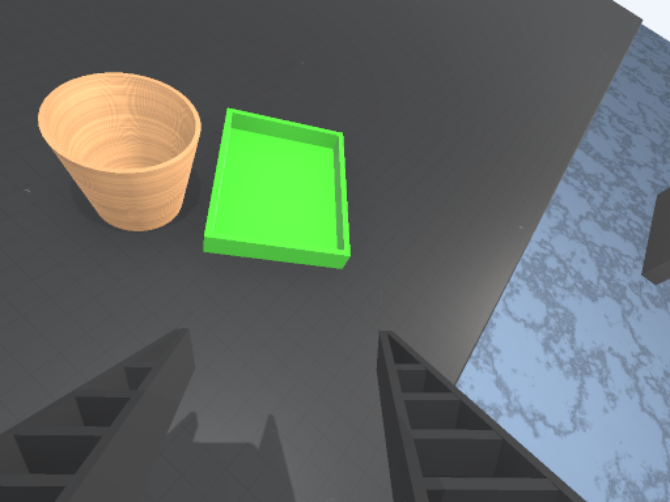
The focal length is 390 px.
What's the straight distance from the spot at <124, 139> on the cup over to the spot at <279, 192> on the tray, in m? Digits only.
0.12
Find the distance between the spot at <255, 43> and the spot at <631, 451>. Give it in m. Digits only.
1.383
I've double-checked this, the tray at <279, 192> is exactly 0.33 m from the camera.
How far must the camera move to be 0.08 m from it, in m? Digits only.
0.25
